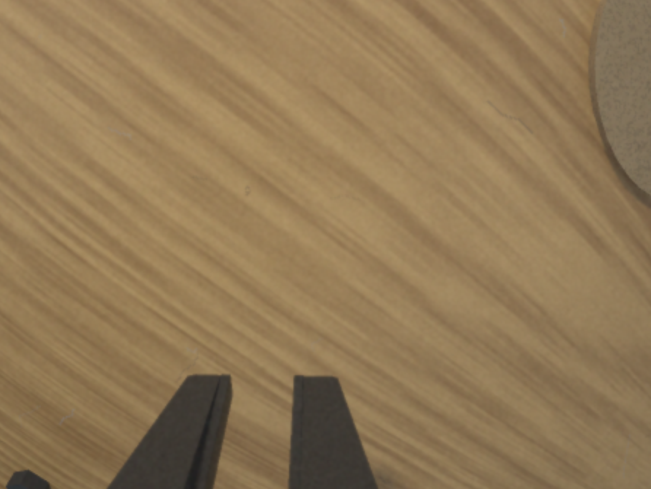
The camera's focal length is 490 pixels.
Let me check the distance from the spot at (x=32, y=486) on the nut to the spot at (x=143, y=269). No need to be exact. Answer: 13 cm
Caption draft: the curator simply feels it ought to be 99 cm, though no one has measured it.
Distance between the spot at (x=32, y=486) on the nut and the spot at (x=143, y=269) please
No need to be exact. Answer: 13 cm
